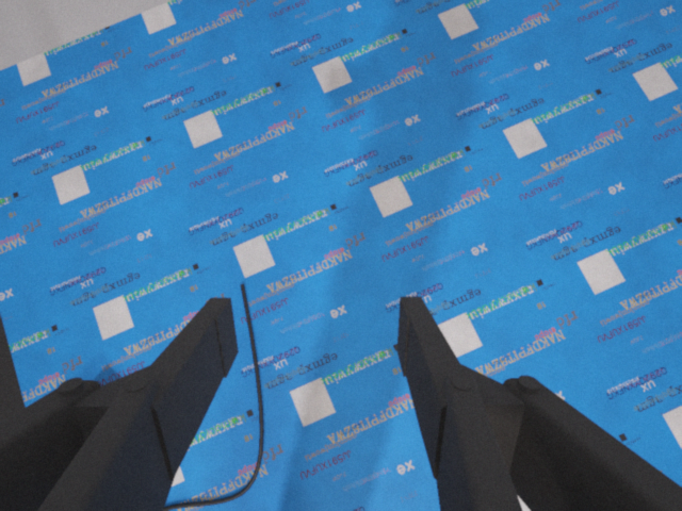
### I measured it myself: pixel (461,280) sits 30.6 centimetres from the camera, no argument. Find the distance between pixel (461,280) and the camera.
It's 30.6 centimetres.

